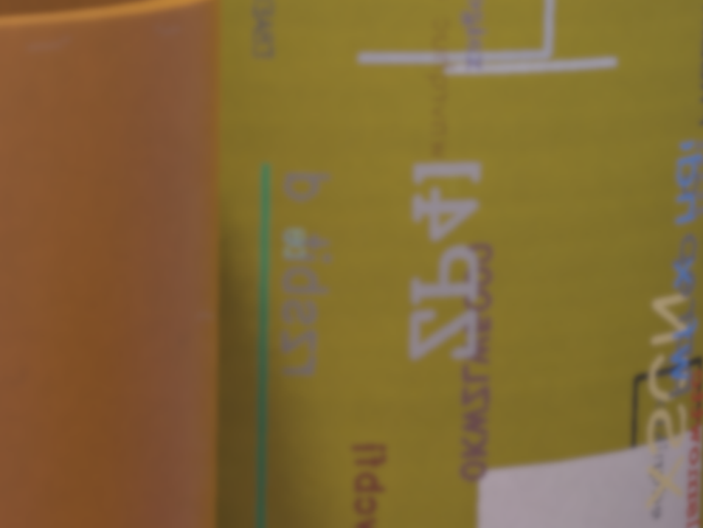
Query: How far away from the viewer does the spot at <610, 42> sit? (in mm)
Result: 276
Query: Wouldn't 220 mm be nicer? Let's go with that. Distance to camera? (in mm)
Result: 276
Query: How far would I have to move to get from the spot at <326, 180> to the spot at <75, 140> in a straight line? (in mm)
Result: 52
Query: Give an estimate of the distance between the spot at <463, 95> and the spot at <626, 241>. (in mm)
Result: 20
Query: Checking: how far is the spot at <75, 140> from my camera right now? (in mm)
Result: 219
